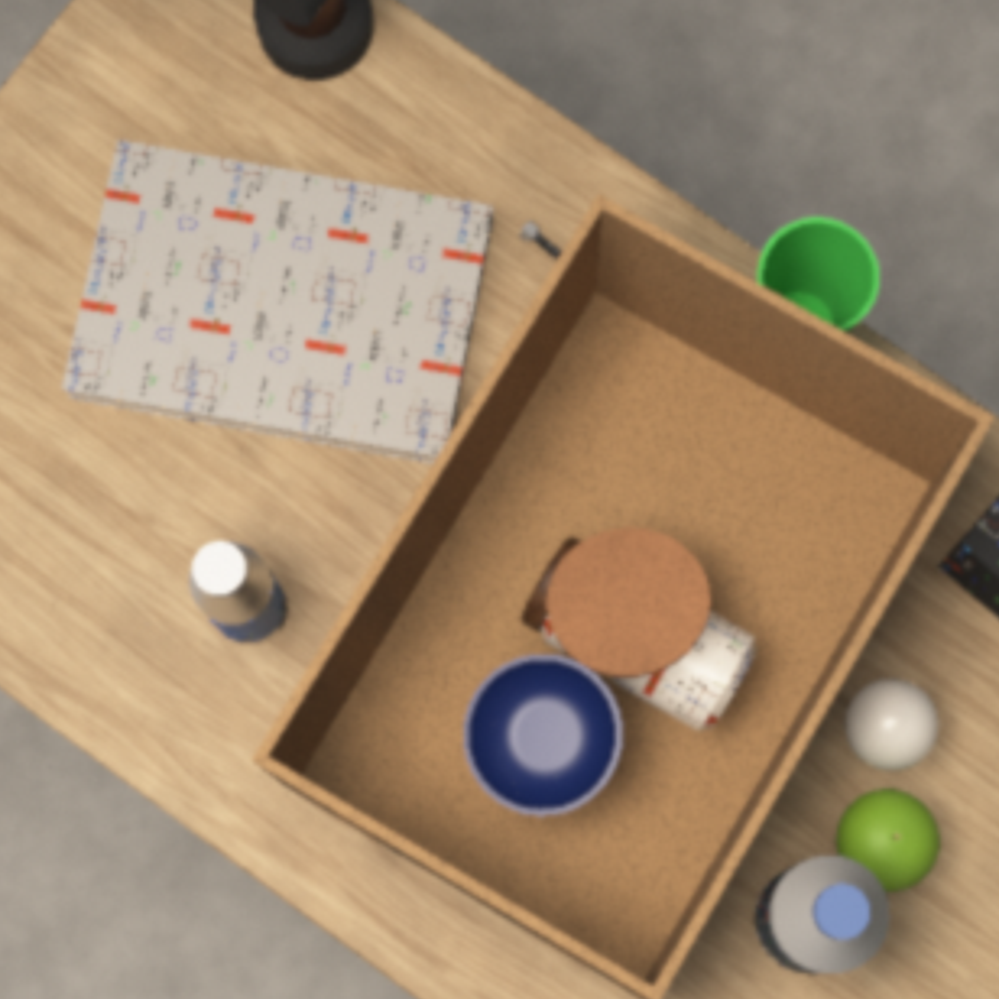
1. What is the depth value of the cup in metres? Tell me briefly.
About 1.47 m.
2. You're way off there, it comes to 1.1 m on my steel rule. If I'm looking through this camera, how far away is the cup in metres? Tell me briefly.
1.1 m, as you mentioned.
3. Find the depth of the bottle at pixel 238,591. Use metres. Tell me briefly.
It's 1.01 m away.
